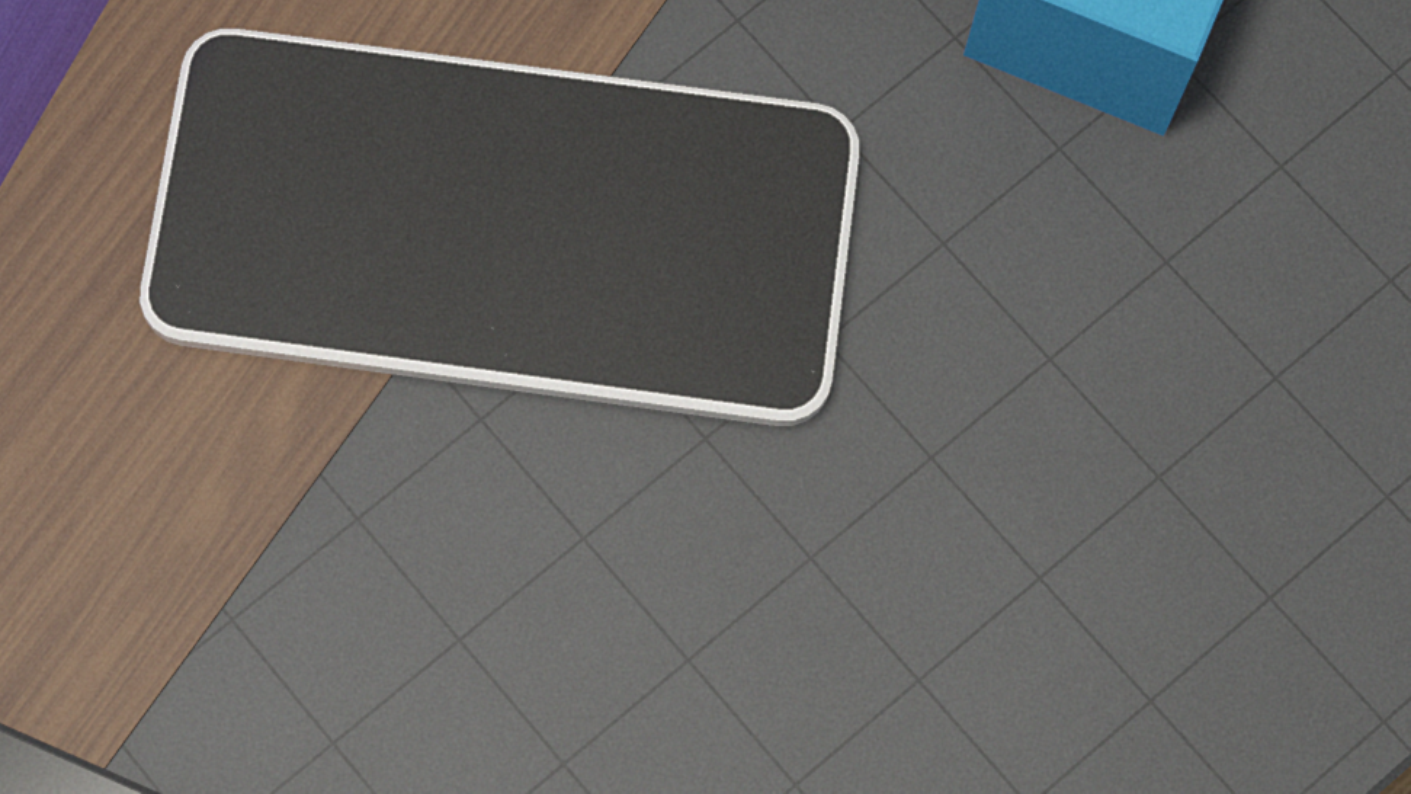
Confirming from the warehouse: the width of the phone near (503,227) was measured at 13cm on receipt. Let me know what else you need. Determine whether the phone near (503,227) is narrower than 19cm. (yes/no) Yes.
